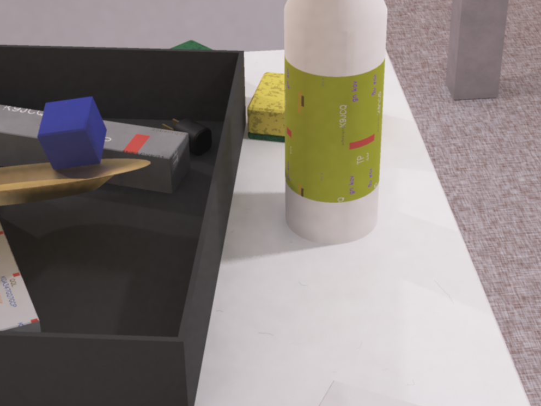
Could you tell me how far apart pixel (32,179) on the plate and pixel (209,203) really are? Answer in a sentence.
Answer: That's roughly 16.8 cm.
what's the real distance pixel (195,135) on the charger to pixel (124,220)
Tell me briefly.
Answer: Close to 11.4 cm.
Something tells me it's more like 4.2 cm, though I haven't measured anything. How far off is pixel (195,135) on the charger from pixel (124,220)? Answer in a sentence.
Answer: It comes to 11.4 cm.
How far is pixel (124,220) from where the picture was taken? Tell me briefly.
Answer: About 93.7 cm from the camera.
